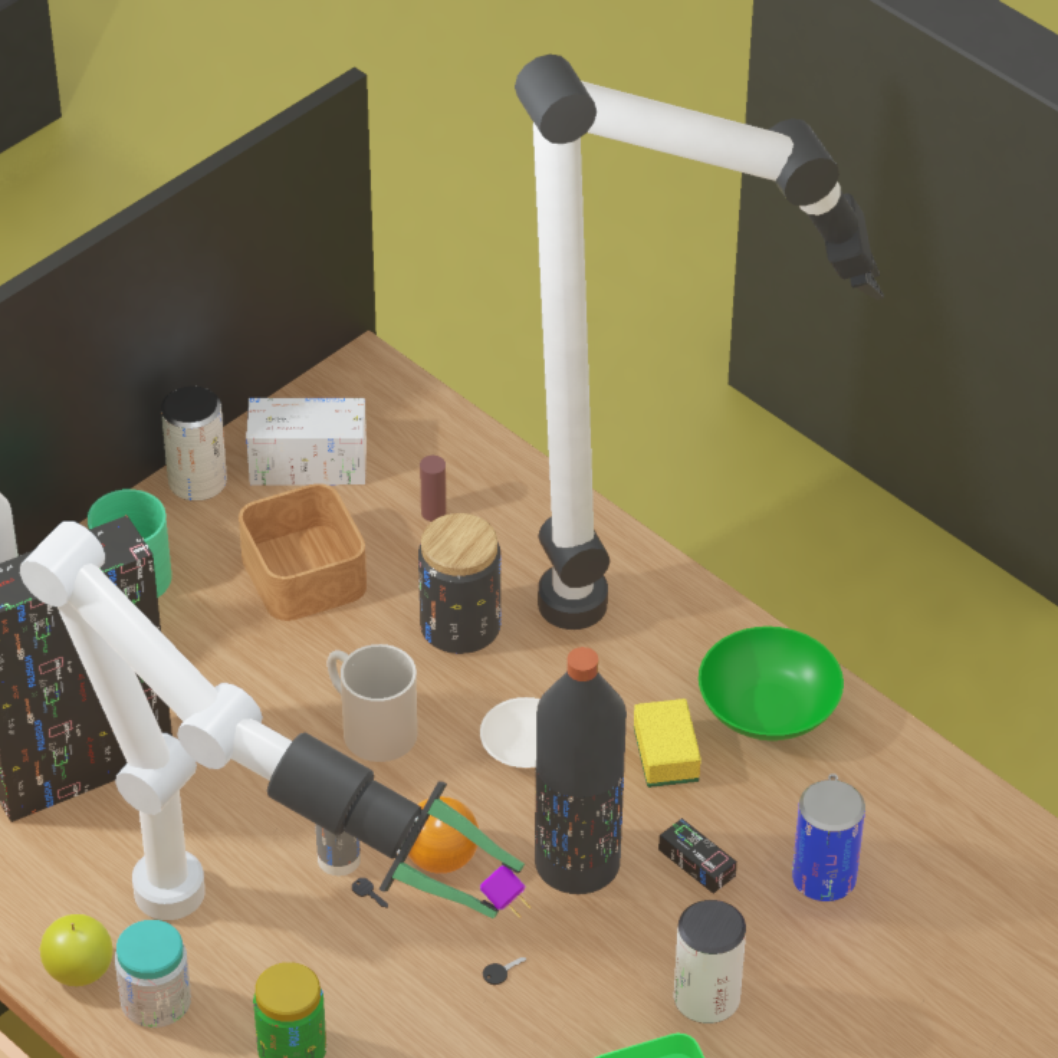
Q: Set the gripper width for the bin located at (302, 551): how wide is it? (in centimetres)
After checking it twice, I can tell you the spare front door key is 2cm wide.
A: 13cm
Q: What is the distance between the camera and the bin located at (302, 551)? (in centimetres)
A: 395cm
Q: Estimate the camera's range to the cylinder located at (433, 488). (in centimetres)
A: 394cm
